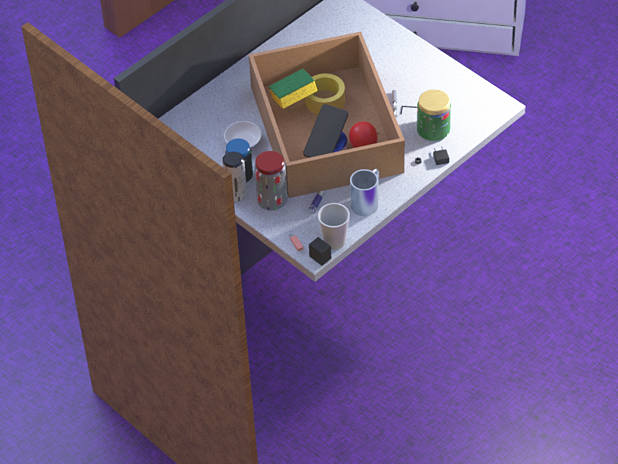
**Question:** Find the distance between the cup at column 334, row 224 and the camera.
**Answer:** The camera is 15.9 ft from the cup at column 334, row 224.

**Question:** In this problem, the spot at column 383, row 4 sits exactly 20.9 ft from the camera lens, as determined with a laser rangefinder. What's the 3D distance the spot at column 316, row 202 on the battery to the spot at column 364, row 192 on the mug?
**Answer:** I get 0.5 ft.

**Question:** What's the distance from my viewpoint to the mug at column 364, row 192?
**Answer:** Depth: 15.9 ft.

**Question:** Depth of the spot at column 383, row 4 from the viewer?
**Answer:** 20.9 ft.

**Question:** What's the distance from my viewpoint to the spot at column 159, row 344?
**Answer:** 16.6 ft from the camera.

